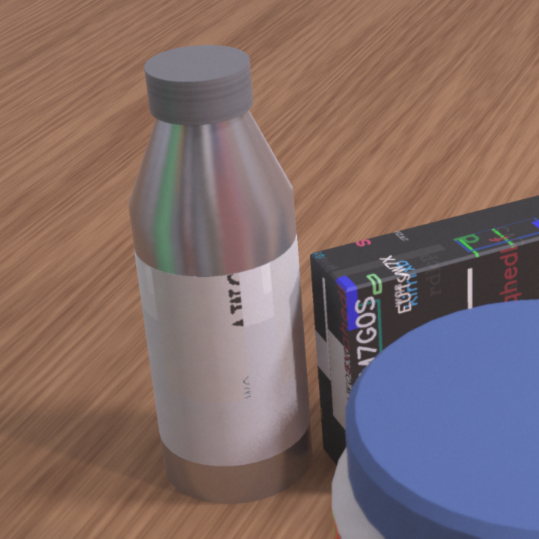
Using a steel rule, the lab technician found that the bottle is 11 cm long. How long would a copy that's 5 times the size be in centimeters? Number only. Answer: 55
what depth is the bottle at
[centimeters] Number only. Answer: 30
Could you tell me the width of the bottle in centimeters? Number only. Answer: 4
